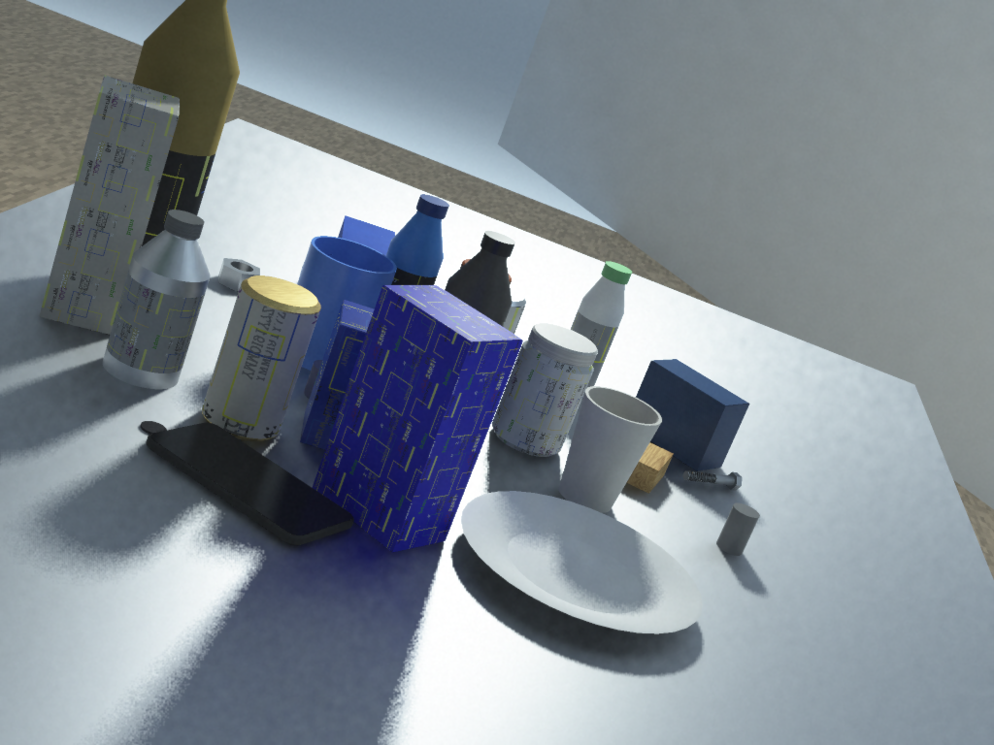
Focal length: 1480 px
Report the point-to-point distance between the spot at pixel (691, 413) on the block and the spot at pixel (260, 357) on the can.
512 millimeters
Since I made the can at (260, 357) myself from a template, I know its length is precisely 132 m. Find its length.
I think there's been a mix-up: it looks like 132 millimeters, not 132 m.
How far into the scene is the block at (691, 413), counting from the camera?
1503 millimeters
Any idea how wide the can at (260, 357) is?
65 millimeters
